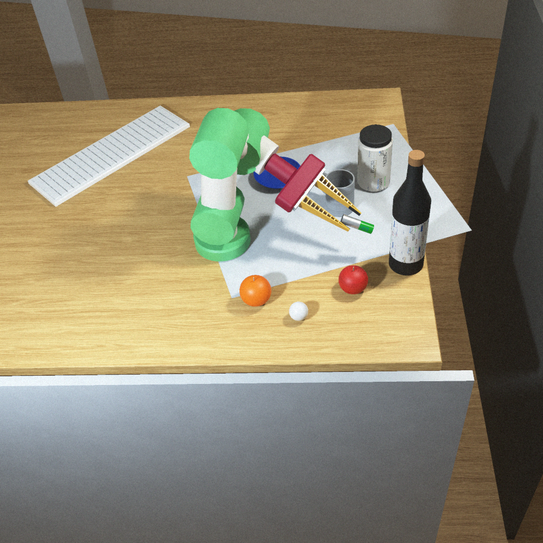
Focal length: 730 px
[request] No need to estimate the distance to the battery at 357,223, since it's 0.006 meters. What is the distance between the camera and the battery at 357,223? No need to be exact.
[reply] I think there's been a mix-up: it looks like 1.5 meters, not 0.006 meters.
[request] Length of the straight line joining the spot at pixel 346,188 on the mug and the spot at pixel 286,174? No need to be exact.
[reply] 0.2 meters.
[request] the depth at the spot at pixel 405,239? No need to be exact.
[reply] 1.5 meters.
